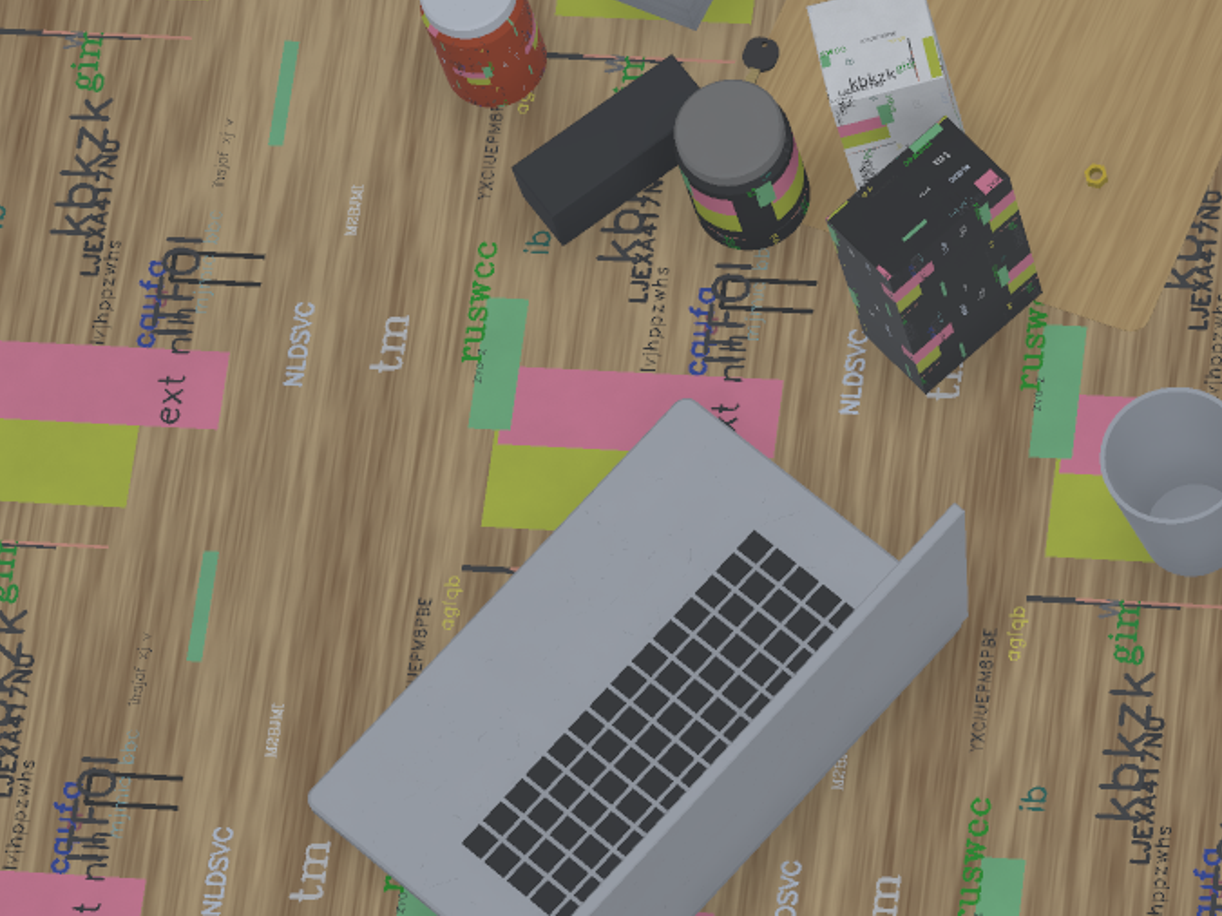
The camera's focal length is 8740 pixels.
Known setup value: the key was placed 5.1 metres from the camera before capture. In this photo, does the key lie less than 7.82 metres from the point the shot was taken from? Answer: Yes
